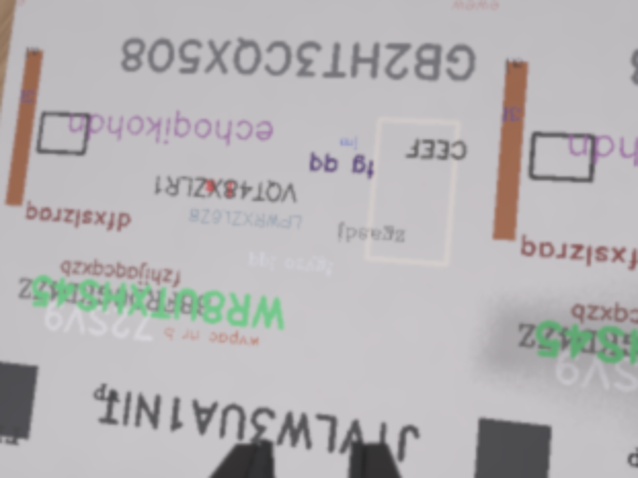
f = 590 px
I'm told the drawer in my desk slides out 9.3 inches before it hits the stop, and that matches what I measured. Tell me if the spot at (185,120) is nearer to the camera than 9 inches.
Yes.
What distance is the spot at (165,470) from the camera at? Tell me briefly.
The z-distance from the camera to the spot at (165,470) is 7 inches.
